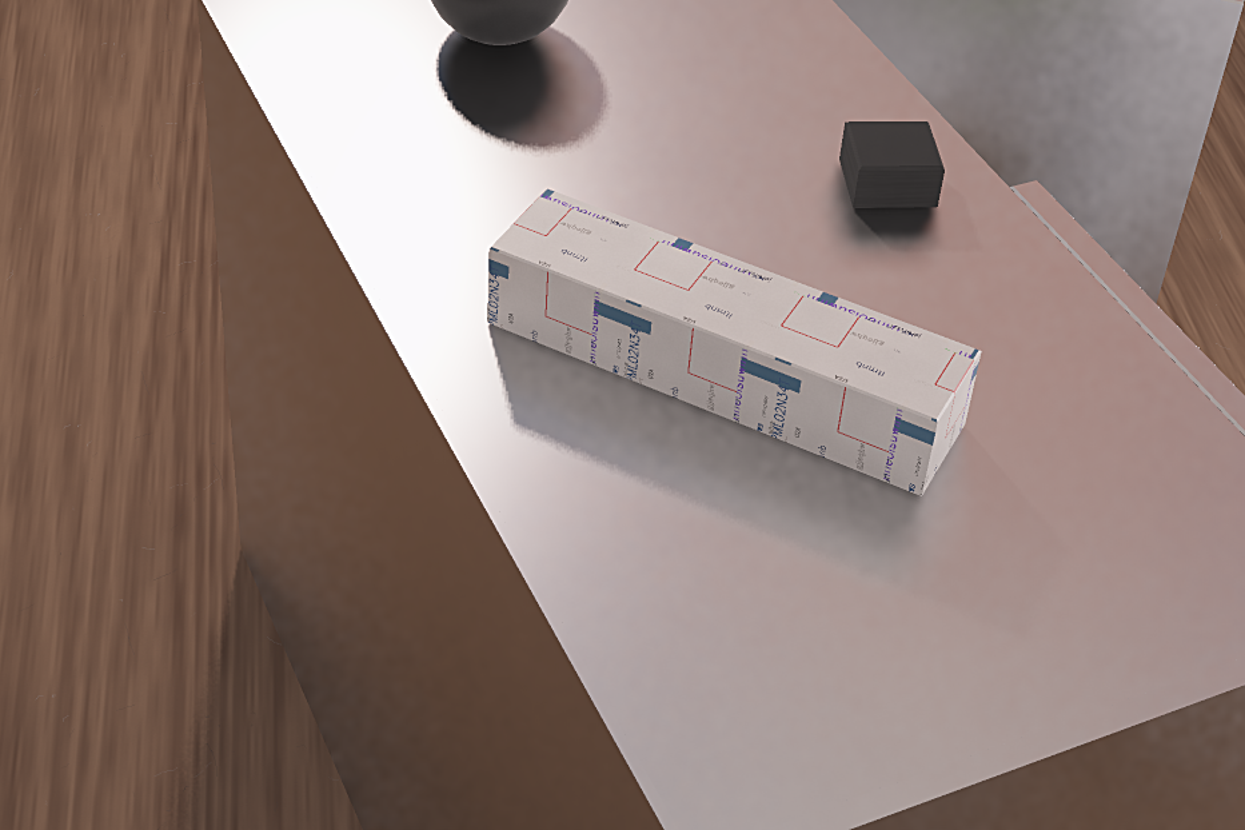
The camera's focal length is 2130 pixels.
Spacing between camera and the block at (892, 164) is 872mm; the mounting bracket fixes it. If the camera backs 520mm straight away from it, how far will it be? 1392mm.
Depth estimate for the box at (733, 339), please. 758mm.
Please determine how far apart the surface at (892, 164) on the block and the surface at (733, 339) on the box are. 150mm.
